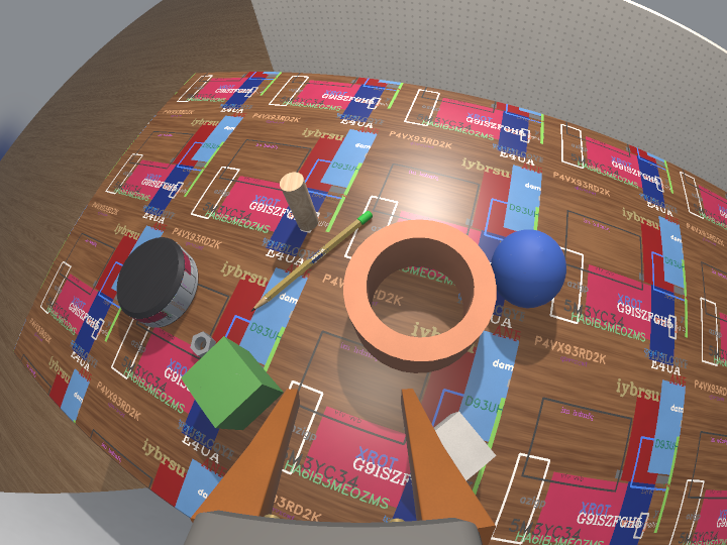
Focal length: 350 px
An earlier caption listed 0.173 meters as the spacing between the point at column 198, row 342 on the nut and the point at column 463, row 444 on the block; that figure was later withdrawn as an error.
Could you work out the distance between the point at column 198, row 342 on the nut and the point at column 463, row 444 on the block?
The distance from the point at column 198, row 342 on the nut to the point at column 463, row 444 on the block is 0.232 meters.
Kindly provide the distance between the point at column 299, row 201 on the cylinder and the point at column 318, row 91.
From the point at column 299, row 201 on the cylinder to the point at column 318, row 91 it is 0.23 meters.
